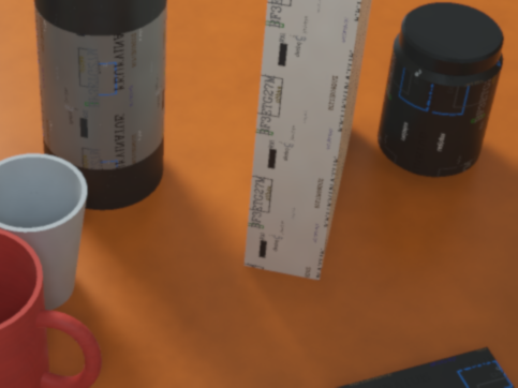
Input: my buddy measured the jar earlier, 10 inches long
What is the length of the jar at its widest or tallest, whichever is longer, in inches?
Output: 10 inches.
